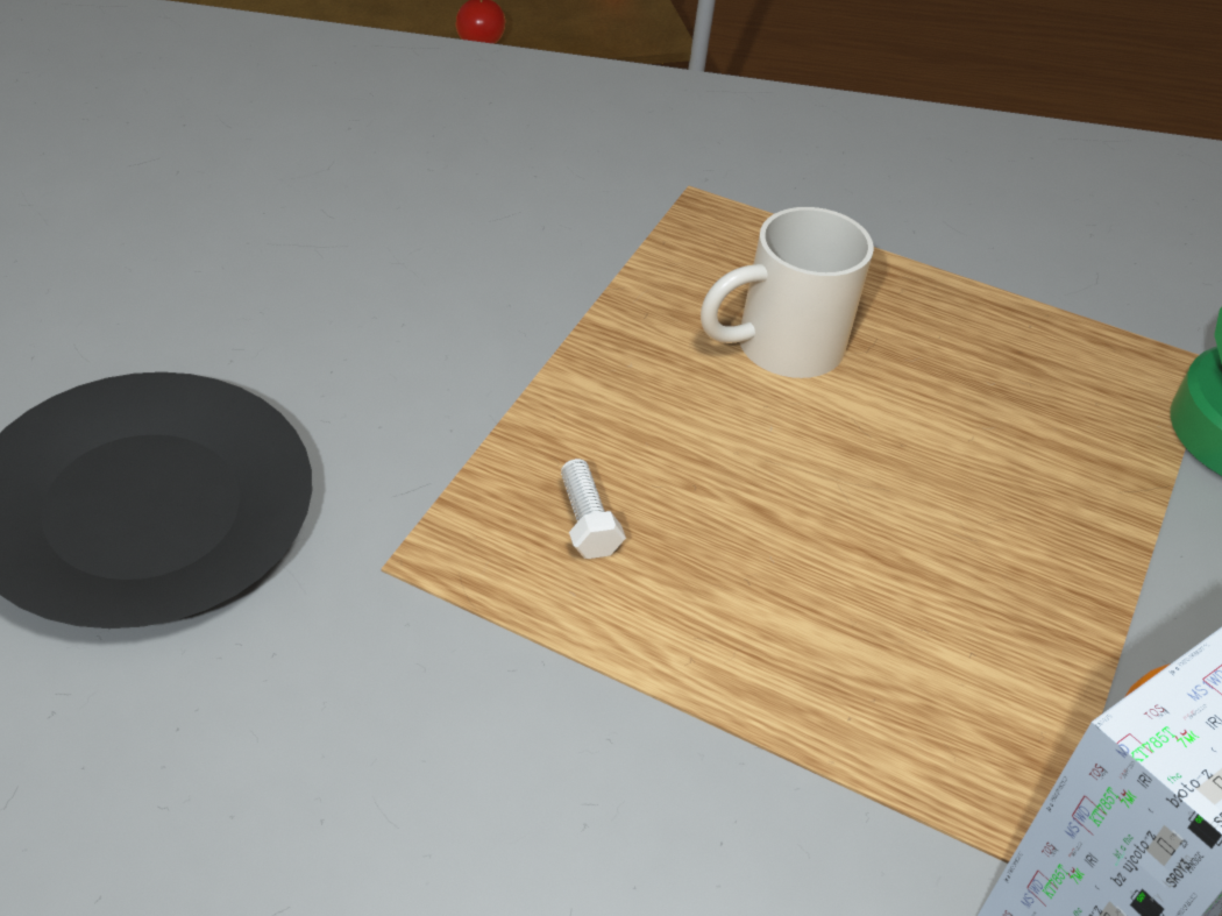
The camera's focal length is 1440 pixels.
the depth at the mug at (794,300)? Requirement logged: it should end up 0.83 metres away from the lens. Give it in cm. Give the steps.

Actual size ≈ 7.8 cm
Opposite edges: (729, 271), (856, 307)
Apparent size = √((856 - 729)² + (307 - 271)²) = 132 px
Distance from the camera = focal length × actual size / apparent size = 1440 × 7.8 / 132 = 85.1 cm
